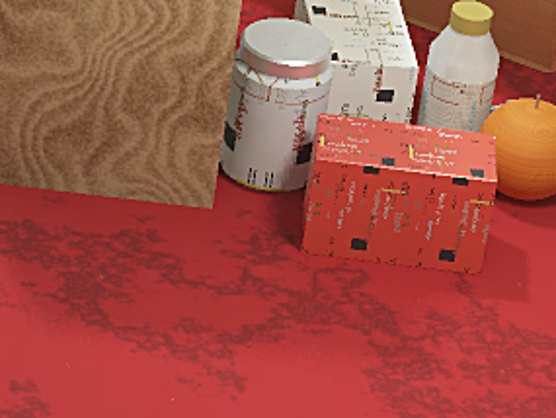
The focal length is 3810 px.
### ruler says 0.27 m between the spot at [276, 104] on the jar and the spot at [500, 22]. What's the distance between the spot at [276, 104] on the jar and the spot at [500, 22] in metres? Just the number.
0.27

